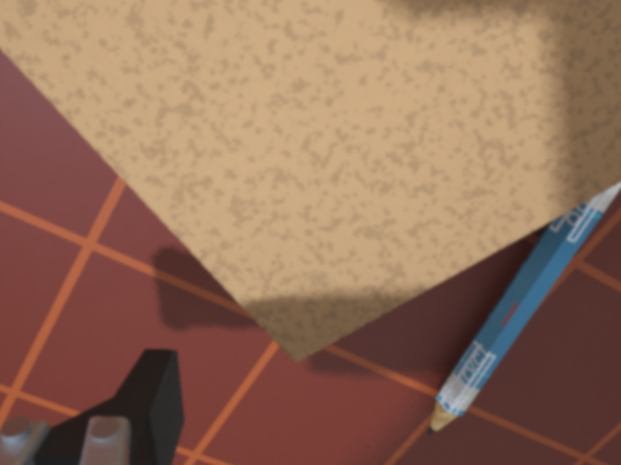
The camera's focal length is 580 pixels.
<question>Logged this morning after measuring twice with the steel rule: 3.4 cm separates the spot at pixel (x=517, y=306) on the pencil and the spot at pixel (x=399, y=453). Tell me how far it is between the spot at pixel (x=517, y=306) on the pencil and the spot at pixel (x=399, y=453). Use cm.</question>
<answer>3.4</answer>
